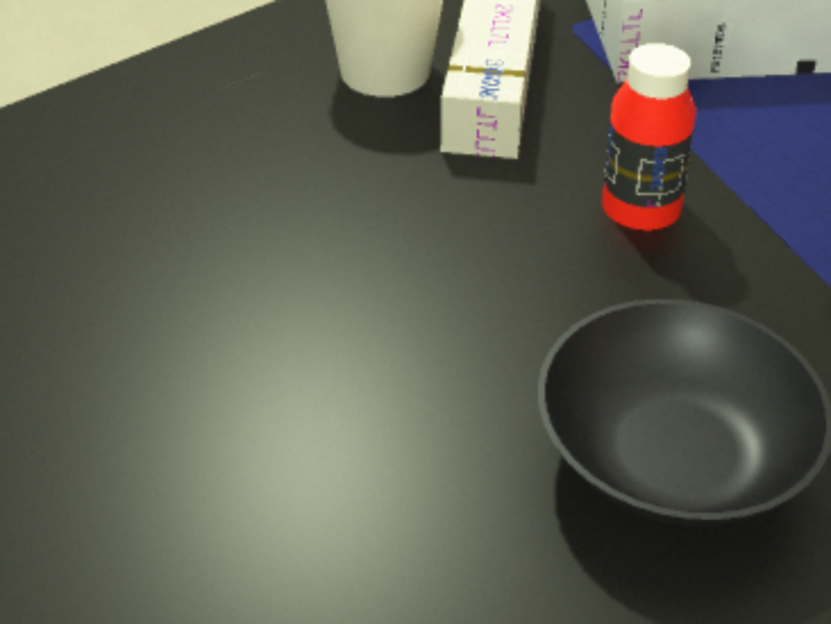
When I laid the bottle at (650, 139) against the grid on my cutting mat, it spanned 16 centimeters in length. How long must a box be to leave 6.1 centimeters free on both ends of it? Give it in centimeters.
28.2 centimeters
